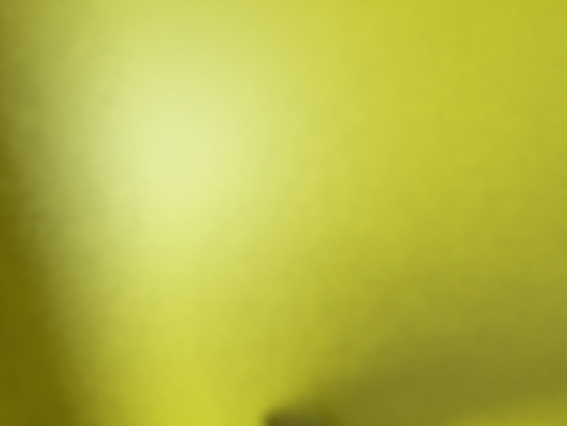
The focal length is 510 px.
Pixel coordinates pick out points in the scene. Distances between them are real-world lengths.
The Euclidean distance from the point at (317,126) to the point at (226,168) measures 19 mm.
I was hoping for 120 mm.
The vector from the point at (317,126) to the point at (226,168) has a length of 19 mm.
